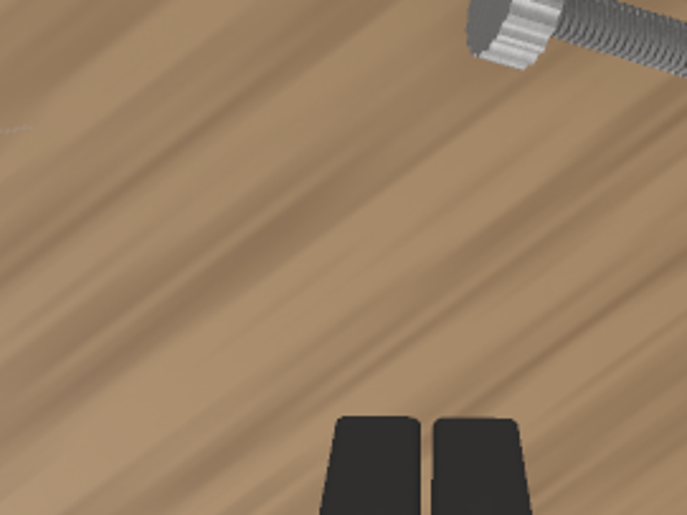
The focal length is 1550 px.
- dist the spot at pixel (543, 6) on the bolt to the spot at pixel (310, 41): 1.1 inches
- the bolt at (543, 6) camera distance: 6.2 inches
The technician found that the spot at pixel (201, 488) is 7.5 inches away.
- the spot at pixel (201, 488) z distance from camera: 7.5 inches
